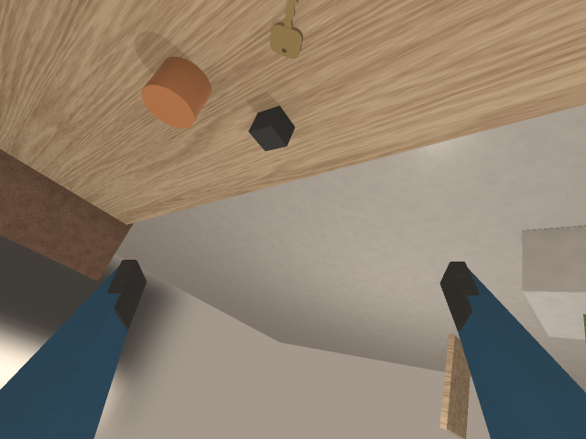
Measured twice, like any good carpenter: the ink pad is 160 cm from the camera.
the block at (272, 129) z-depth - 32.6 cm.
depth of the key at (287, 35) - 26.8 cm.
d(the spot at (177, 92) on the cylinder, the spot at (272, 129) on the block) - 8.9 cm.
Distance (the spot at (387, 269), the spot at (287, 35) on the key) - 218.8 cm.
